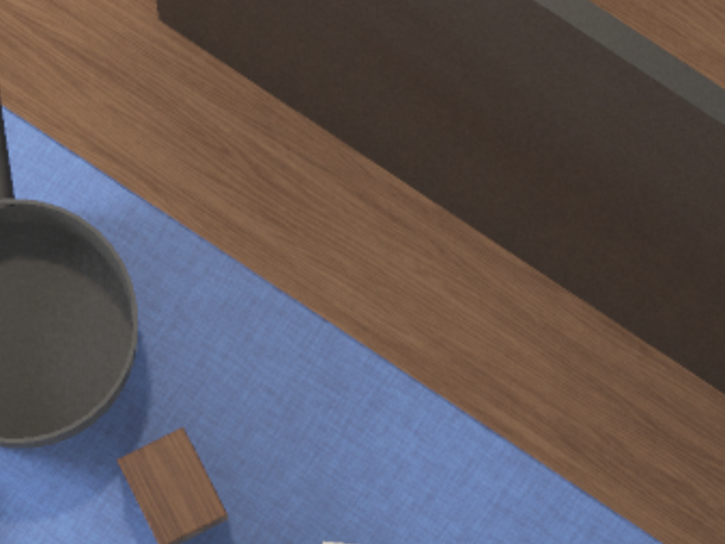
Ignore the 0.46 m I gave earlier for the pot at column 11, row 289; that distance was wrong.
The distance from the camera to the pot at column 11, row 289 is 3.15 m.
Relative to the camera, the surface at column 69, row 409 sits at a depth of 3.15 m.
